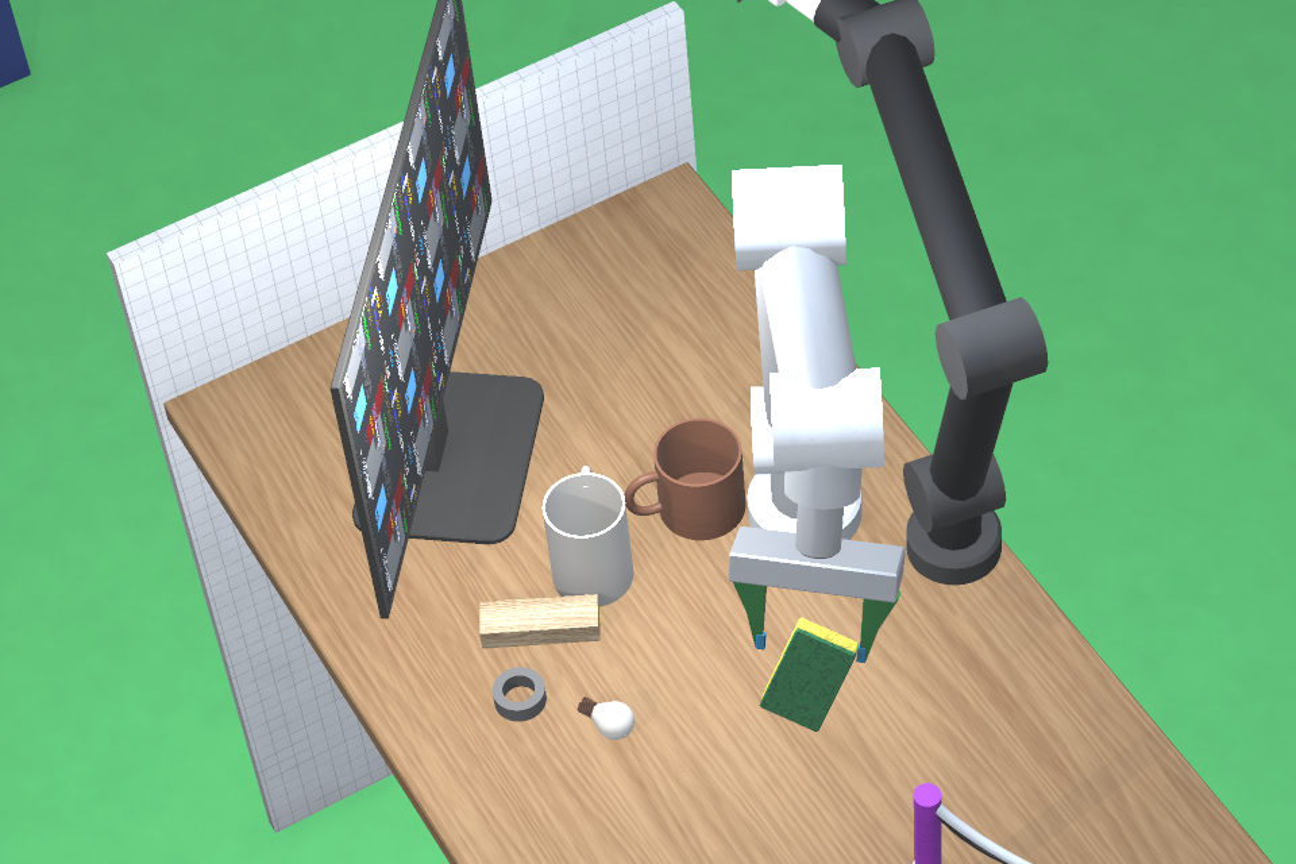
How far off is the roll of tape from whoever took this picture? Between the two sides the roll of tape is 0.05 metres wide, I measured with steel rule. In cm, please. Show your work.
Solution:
Actual size ≈ 5.0 cm (your figure)
Edge pixels: (495, 698), (544, 690)
Apparent size = sqrt((544 - 495)^2 + (698 - 690)^2) = 50 px
Focal length ≈ 3320 px
Distance from the camera = focal length * actual size / apparent size = 3320 * 5.0 / 50 = 332.0 cm
